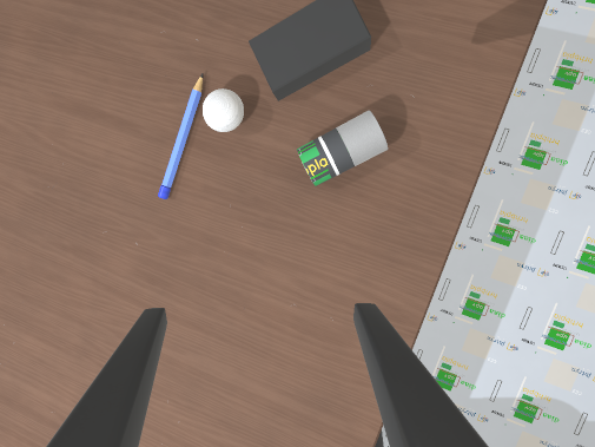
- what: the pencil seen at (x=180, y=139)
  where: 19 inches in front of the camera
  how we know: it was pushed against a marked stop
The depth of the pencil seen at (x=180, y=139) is 19 inches.
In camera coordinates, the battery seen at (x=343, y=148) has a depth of 16.7 inches.
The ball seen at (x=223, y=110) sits 17.4 inches from the camera.
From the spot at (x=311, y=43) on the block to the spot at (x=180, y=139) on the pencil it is 7.1 inches.
